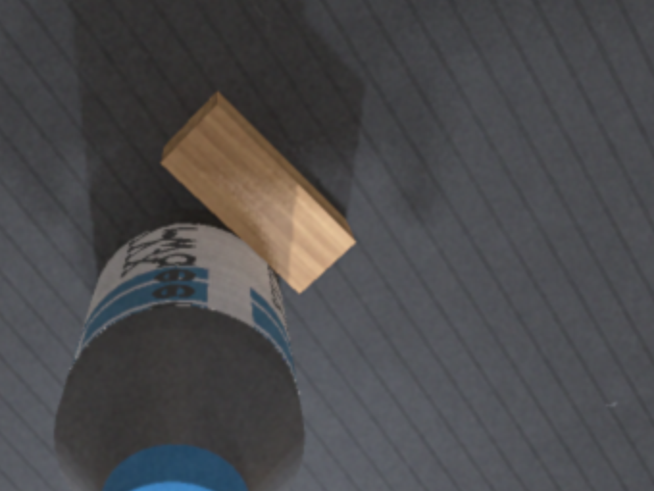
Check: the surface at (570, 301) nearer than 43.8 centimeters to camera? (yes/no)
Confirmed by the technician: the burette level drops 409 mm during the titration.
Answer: yes
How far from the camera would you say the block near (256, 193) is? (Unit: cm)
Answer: 25.1 centimeters
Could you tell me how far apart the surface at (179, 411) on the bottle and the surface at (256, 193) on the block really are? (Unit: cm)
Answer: 8.9 centimeters
